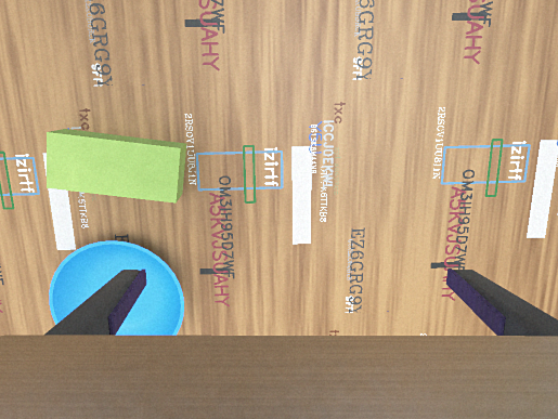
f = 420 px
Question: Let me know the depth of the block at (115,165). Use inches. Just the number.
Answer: 12.2

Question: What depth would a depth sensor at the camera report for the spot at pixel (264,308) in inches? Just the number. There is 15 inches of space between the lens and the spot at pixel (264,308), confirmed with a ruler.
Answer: 15

